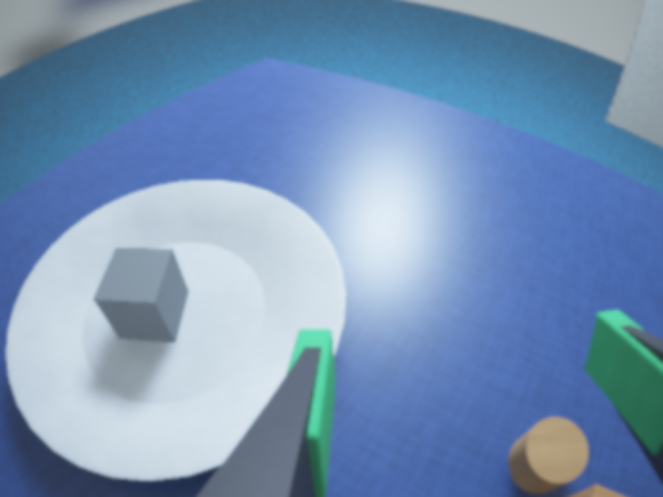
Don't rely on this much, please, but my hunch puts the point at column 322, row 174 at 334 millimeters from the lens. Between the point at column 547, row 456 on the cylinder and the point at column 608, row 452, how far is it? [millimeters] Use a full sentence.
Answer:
Taking depth into account, the point at column 547, row 456 on the cylinder and the point at column 608, row 452 are 50 millimeters apart.
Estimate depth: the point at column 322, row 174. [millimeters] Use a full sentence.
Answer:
Relative to the camera, the point at column 322, row 174 sits at a depth of 291 millimeters.
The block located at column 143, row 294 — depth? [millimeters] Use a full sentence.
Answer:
Measured from the camera, the block located at column 143, row 294 is 164 millimeters away.
